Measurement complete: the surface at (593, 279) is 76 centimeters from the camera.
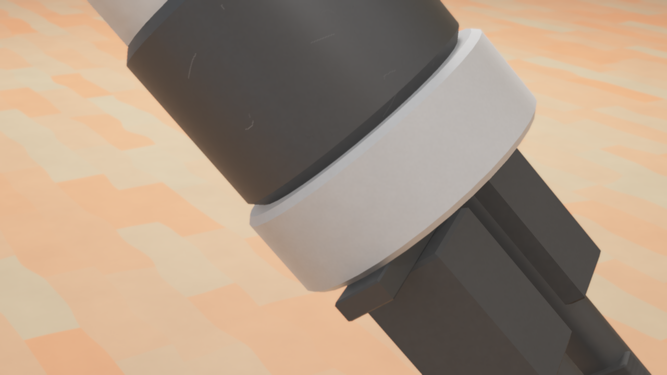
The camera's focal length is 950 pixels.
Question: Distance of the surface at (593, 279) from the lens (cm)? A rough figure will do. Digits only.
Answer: 76

